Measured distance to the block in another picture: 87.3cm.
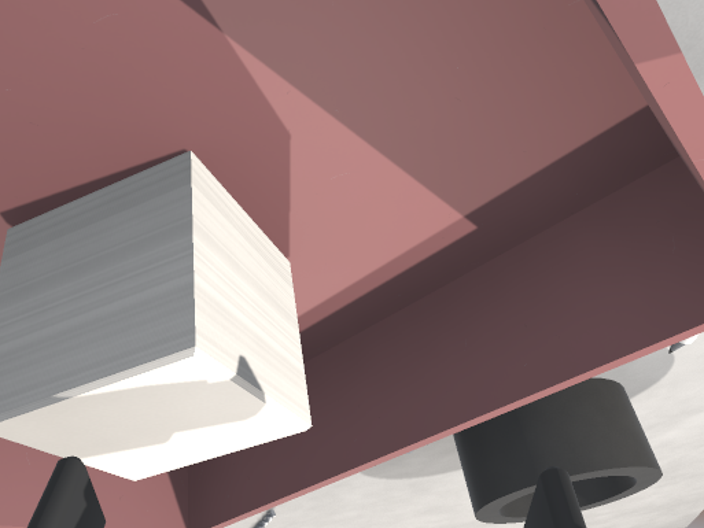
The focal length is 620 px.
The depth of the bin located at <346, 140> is 15.7cm.
